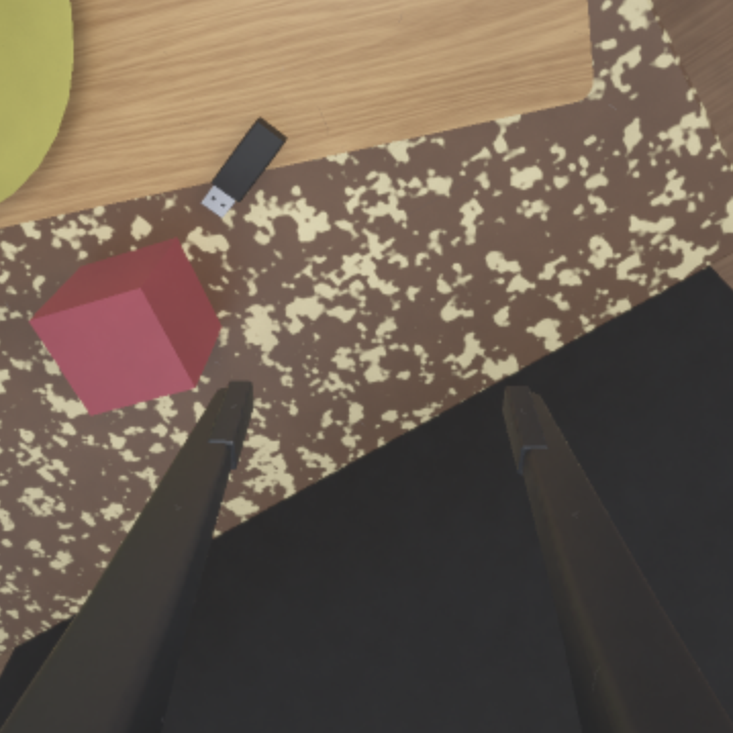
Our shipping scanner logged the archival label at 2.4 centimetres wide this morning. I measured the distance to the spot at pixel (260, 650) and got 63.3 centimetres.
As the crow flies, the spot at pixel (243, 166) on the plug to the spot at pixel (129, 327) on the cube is 8.6 centimetres.
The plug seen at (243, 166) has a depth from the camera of 29 centimetres.
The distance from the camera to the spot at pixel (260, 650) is 63.3 centimetres.
